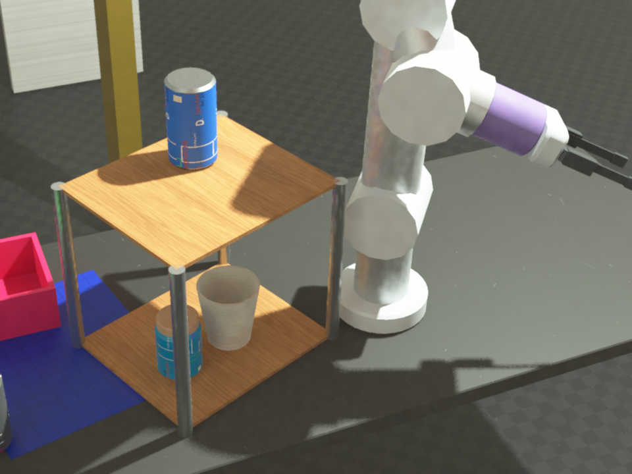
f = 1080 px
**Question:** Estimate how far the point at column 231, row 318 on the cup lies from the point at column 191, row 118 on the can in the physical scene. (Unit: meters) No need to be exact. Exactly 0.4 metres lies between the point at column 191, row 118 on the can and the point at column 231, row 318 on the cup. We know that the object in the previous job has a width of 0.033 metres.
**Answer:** 0.4 metres

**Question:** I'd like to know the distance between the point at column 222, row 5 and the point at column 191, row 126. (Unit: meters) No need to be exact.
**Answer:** ~4.3 metres

